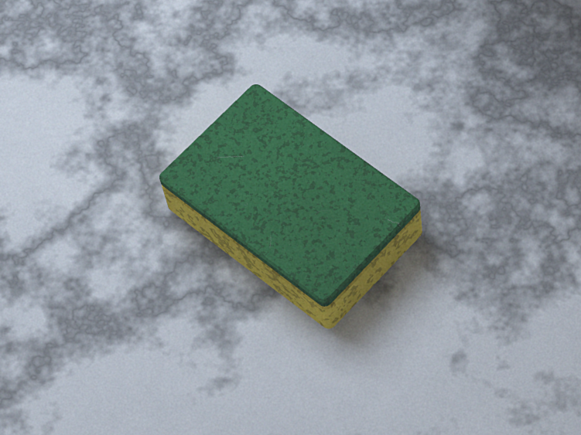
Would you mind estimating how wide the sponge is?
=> 7 cm.
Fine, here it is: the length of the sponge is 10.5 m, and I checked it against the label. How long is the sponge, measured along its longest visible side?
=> Roughly 10.5 cm. The 10.5 m figure must have the wrong number or unit.
